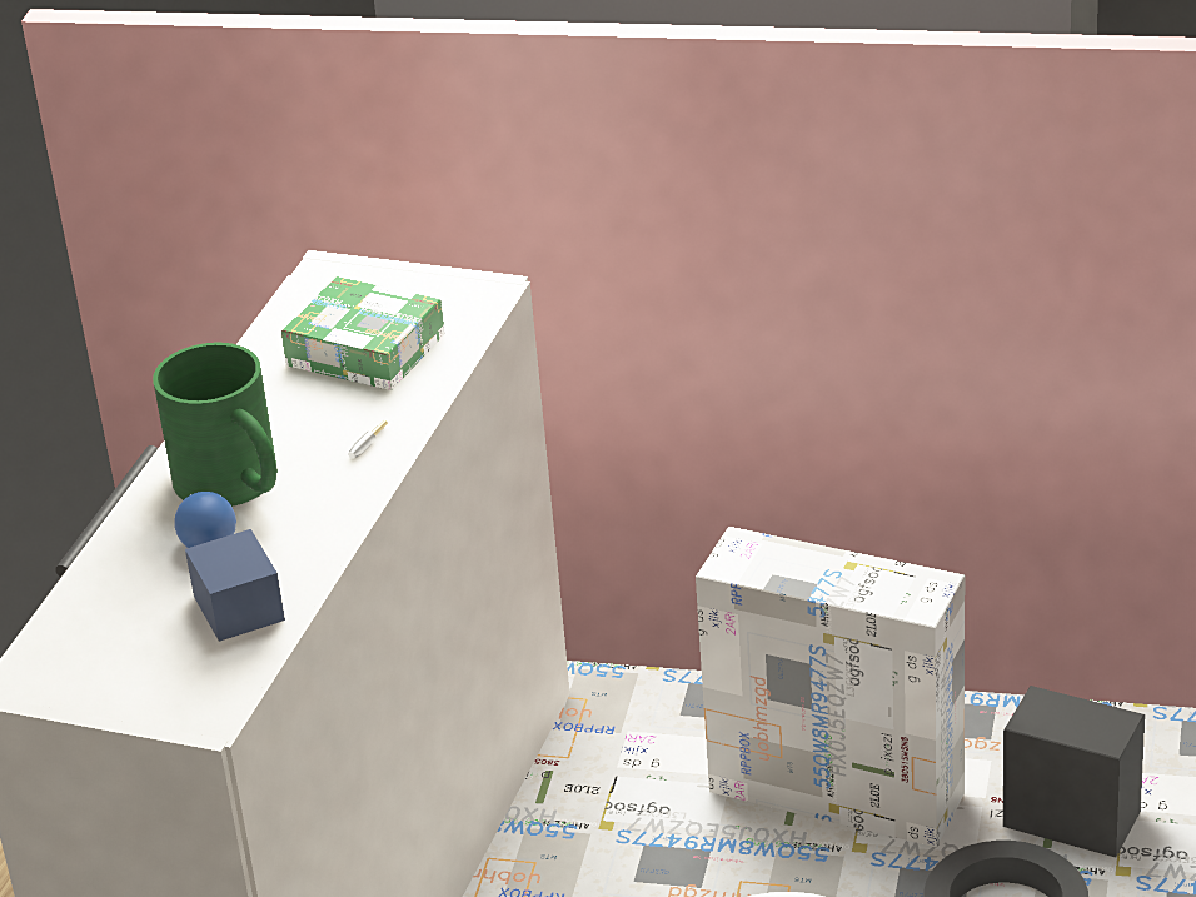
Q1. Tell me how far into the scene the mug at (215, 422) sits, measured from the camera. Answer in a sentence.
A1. Measured from the camera, the mug at (215, 422) is 1.94m away.

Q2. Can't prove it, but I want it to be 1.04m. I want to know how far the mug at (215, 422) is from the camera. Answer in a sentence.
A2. The distance between the lens and the mug at (215, 422) is 1.94m.

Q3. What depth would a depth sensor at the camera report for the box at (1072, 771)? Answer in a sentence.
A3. Relative to the camera, the box at (1072, 771) sits at a depth of 2.15m.

